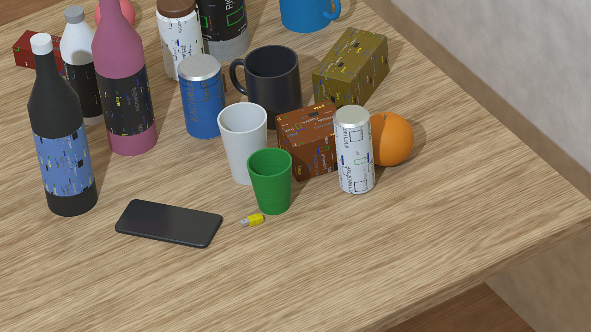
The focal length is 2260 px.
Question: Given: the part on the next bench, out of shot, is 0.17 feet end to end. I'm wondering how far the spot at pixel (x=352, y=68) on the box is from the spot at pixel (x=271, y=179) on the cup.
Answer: Estimated: 0.9 feet.

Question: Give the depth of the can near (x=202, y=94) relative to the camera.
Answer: Roughly 11.1 feet from the viewpoint.

